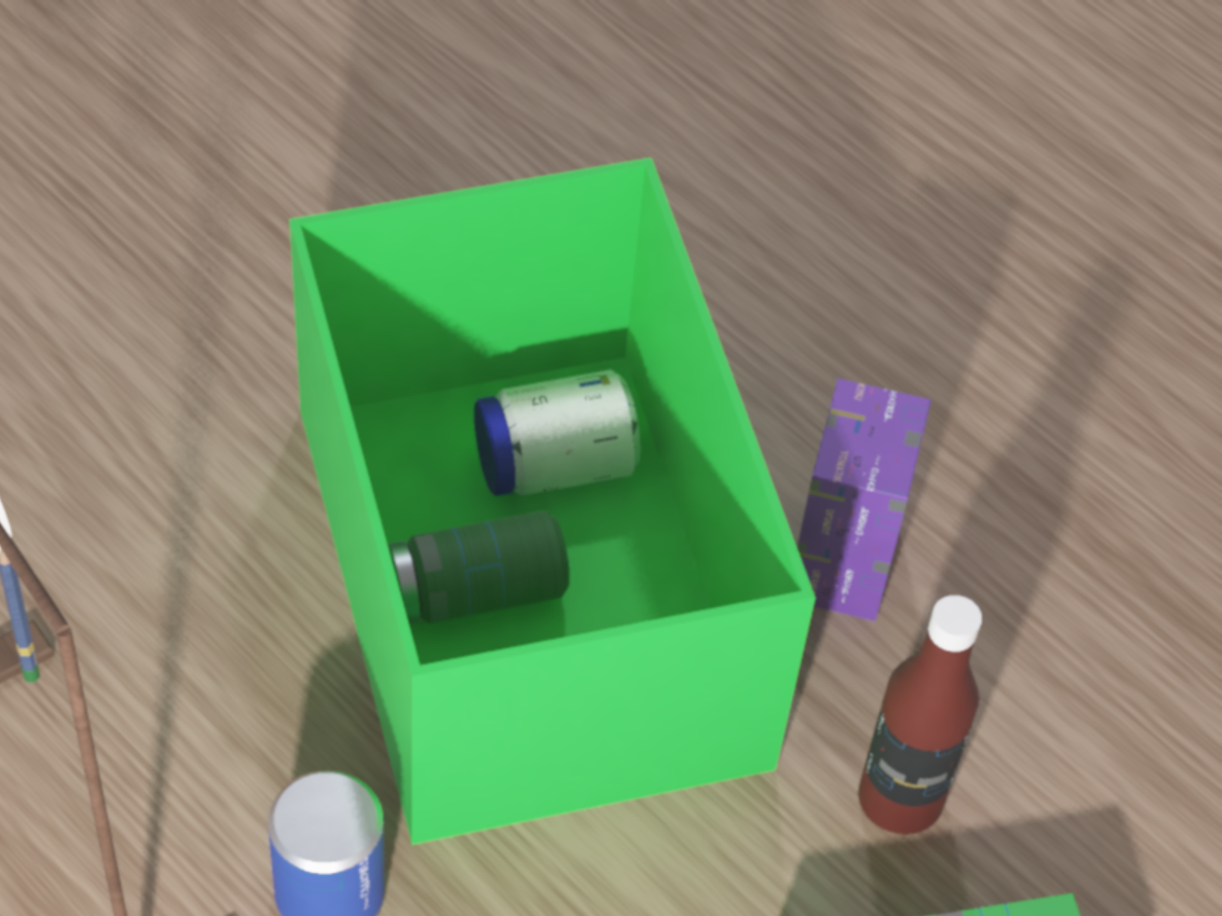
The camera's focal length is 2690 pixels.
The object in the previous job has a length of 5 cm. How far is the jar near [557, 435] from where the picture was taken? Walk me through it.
Real size ≈ 11.7 cm
Edge pixels: (477, 449), (635, 420)
Apparent size = √((635 - 477)² + (449 - 420)²) = 161 px
Depth = focal length · real size / apparent size = 2690 · 11.7 / 161 = 195.5 cm
